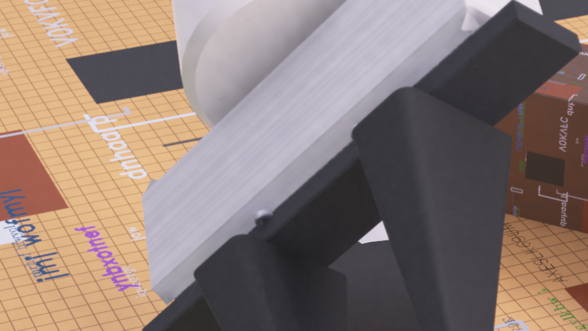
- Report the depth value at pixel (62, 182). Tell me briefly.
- The distance from the camera to pixel (62, 182) is 105 centimeters.
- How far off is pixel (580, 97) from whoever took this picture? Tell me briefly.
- The depth of pixel (580, 97) is 96.7 centimeters.
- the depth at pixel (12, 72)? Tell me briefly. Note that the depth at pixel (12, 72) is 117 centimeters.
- Along the camera's viewing axis, pixel (12, 72) is 117 centimeters out.
